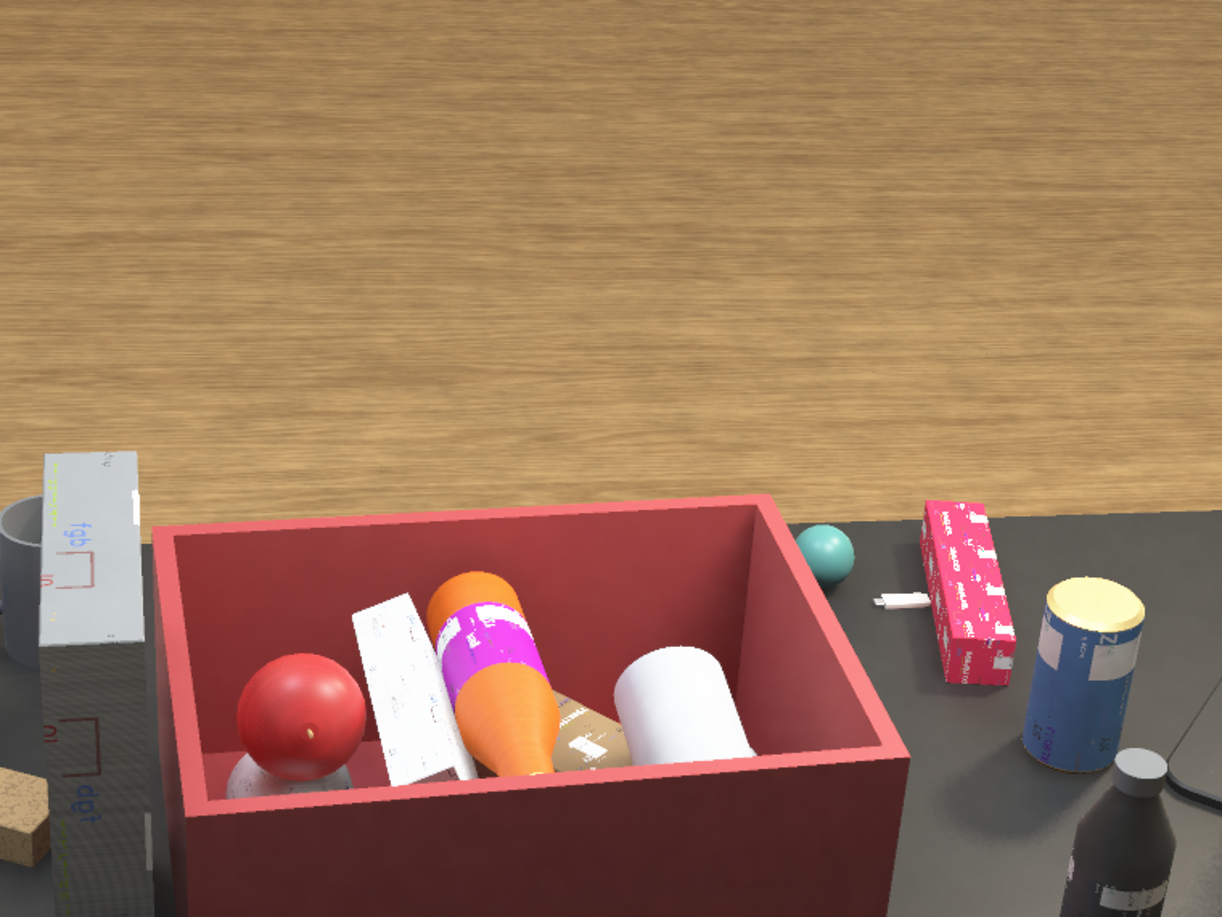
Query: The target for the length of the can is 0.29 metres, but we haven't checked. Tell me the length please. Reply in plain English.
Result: It measures roughly 0.13 metres.
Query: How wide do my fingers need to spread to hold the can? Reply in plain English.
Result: Approximately 0.06 metres.
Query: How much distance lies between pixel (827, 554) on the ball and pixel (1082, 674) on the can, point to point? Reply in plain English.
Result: I'd say 0.27 metres.
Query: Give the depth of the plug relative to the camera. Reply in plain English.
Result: Around 1.87 metres.
